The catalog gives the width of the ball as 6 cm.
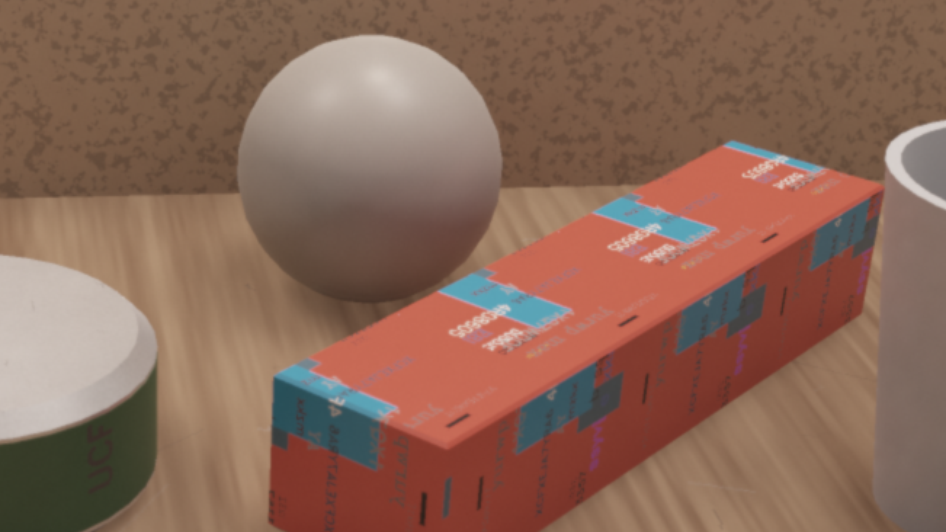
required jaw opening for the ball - 6 cm
